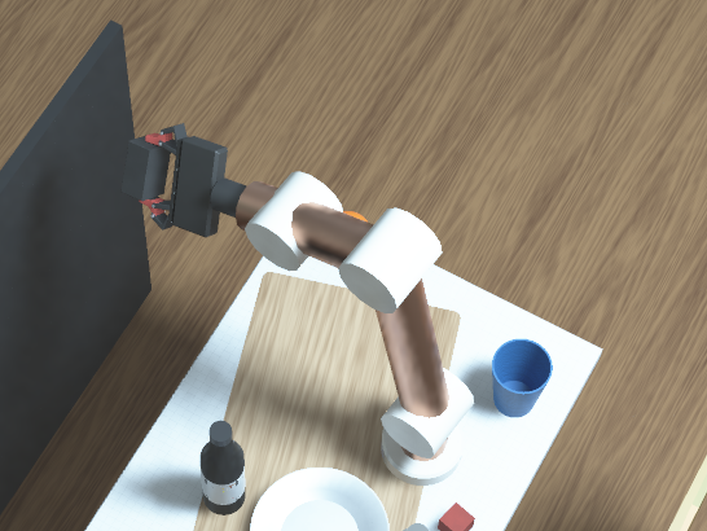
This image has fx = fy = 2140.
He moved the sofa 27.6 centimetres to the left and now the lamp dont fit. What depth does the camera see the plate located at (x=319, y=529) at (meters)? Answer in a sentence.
I'd estimate 2.98 m.
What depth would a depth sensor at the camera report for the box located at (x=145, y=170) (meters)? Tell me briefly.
Roughly 2.87 m.
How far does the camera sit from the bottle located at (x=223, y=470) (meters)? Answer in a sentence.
The bottle located at (x=223, y=470) sits about 2.85 m away.
